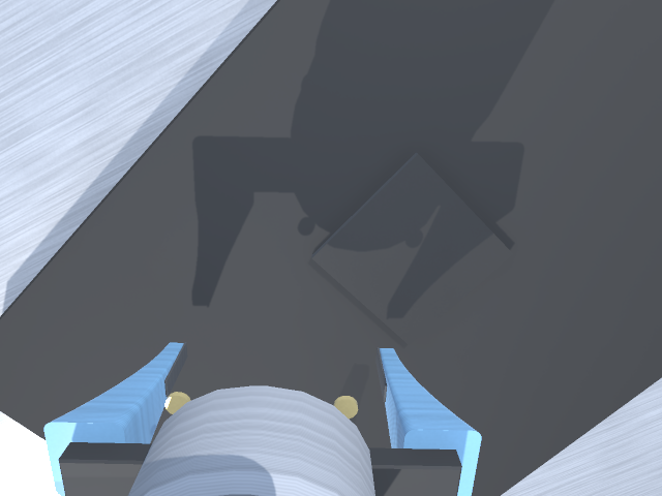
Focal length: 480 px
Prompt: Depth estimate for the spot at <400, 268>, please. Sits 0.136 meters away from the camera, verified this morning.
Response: 0.136 meters

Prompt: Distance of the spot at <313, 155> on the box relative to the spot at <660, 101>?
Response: 0.093 meters

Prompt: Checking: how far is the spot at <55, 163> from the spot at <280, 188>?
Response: 0.077 meters

